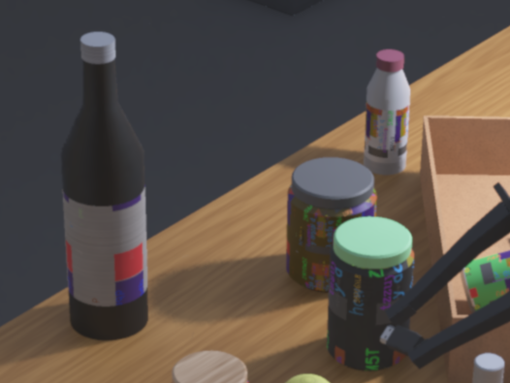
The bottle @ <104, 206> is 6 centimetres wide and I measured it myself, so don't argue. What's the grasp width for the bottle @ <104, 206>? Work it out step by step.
True span = 6.0 cm (as stated)
So the width is 6.0 cm.
